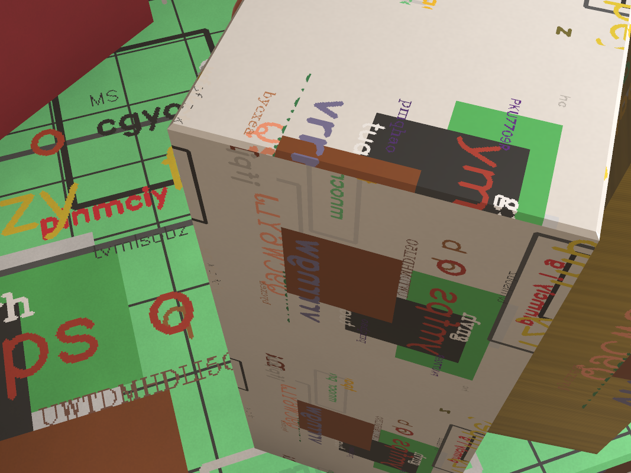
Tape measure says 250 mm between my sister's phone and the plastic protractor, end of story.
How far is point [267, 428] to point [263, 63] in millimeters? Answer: Approximately 142 mm.
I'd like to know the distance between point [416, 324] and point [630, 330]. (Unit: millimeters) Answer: About 70 mm.
